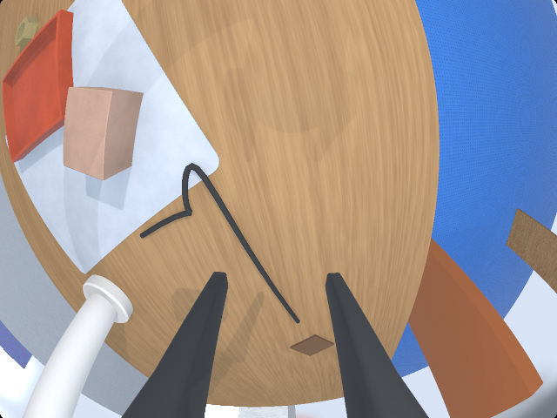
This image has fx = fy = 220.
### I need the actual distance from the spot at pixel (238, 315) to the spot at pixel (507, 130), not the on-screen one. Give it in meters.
2.127 metres

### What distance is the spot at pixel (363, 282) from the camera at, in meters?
0.233 metres

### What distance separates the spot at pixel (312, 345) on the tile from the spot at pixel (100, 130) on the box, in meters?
0.368 metres

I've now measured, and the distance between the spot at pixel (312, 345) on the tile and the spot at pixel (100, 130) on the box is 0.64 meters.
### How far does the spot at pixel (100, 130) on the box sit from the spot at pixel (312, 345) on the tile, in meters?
0.64 metres

